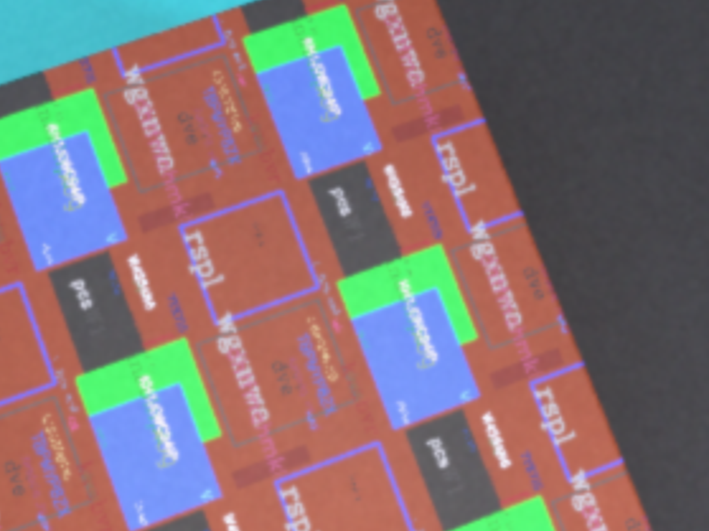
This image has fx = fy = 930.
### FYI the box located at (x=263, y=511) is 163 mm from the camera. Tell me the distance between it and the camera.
163 mm

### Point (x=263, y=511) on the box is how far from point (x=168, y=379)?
29 mm

